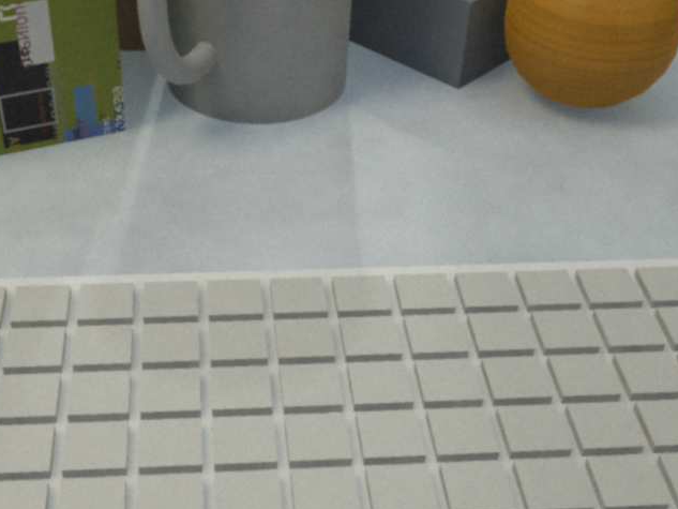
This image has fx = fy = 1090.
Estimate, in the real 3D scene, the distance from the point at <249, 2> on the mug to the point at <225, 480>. 200 millimeters.
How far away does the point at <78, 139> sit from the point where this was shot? 415 millimeters.
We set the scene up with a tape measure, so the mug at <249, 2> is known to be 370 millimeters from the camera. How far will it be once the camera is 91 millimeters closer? 279 millimeters.
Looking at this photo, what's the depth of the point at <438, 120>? 408 millimeters.
